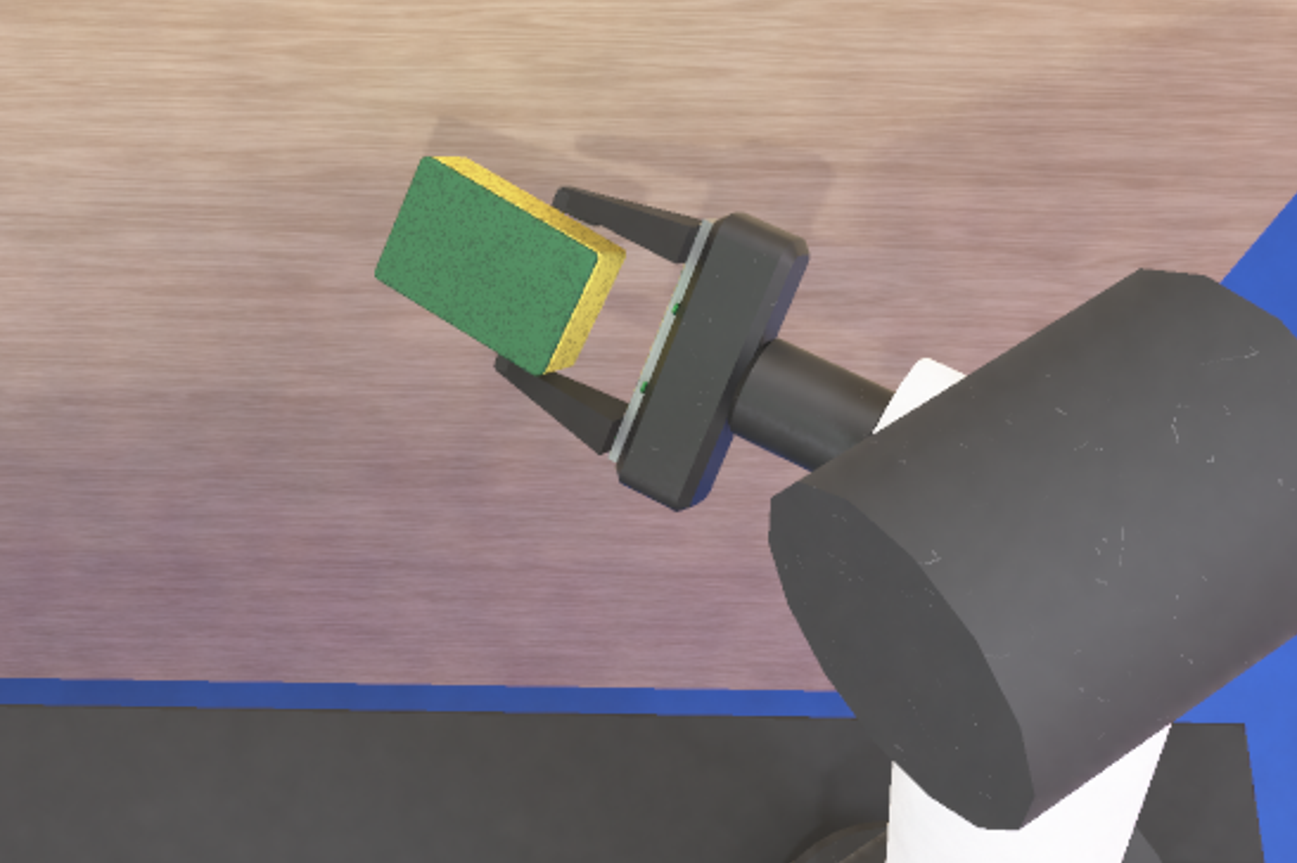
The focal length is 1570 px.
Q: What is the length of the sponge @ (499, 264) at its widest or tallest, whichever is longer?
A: ~9.2 cm
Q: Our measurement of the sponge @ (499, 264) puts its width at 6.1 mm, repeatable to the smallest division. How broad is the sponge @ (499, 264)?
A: 6.1 mm can't be right. It looks like about 6.1 cm.
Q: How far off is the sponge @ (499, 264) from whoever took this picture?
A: ~63.5 cm
